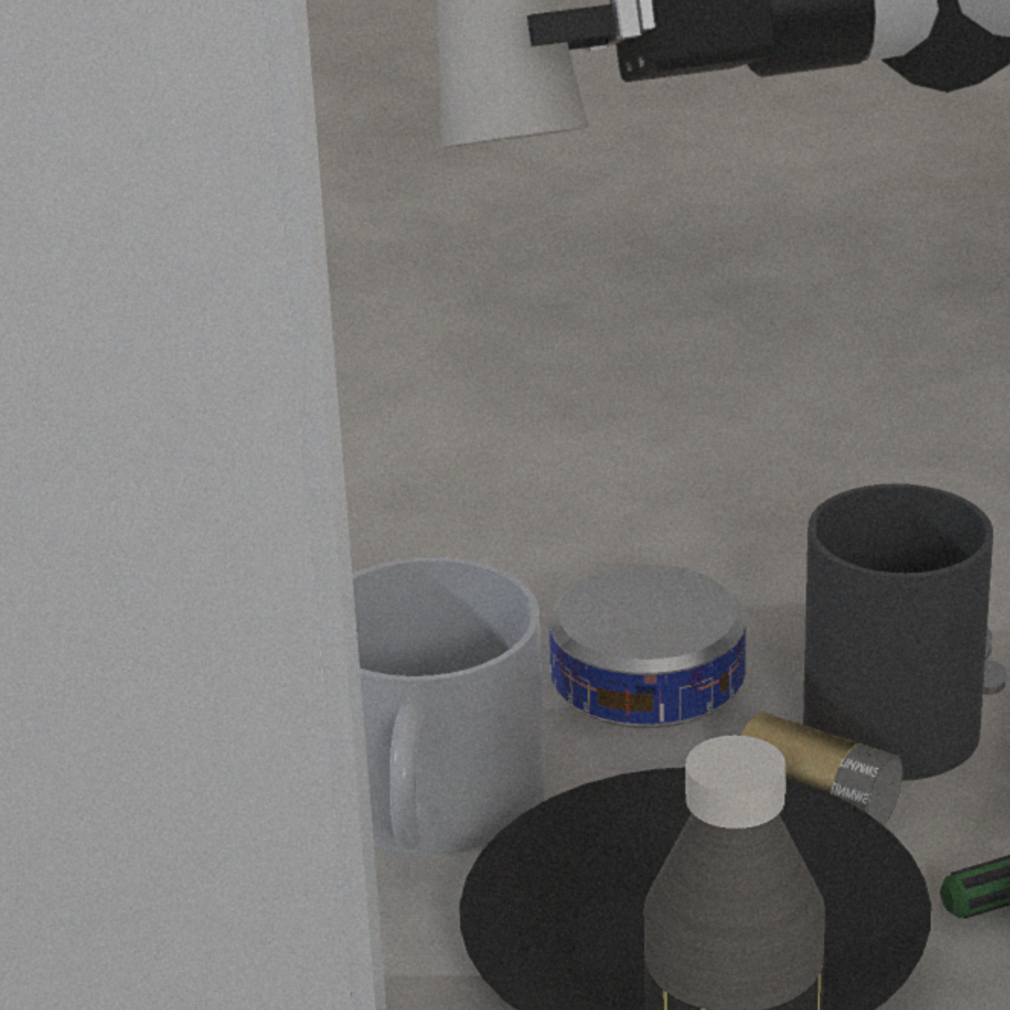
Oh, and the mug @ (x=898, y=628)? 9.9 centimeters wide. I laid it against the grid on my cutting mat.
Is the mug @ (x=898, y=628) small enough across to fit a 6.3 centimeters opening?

No.

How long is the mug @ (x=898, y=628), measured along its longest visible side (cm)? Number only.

15.4

